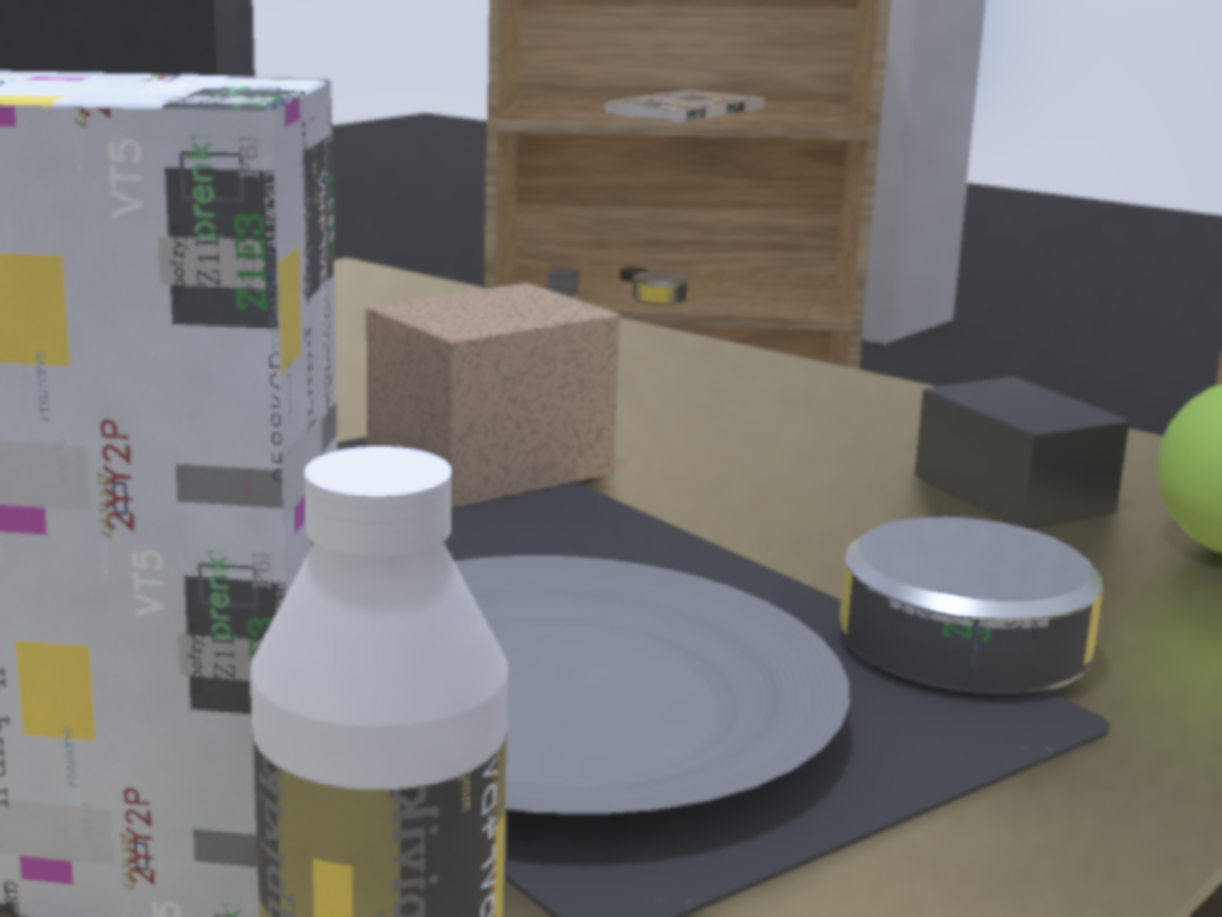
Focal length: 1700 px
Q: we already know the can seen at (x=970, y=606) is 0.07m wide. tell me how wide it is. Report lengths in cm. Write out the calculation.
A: True span: about 7.0 cm (given)
No estimate is needed, so the answer is 7.0 cm.
